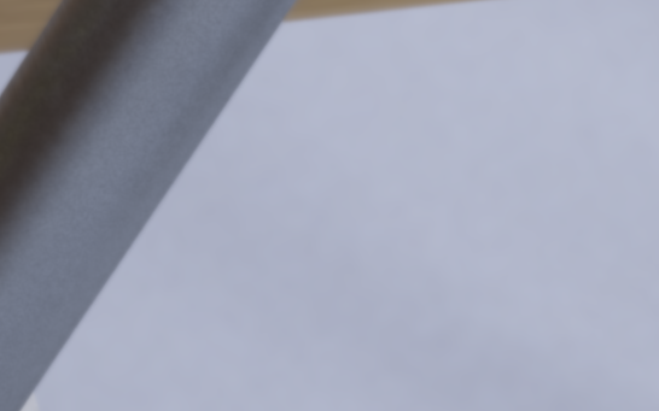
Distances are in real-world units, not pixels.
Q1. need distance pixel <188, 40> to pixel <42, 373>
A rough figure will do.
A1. 8 cm

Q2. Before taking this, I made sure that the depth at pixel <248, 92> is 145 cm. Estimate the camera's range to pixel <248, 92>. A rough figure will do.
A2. 145 cm

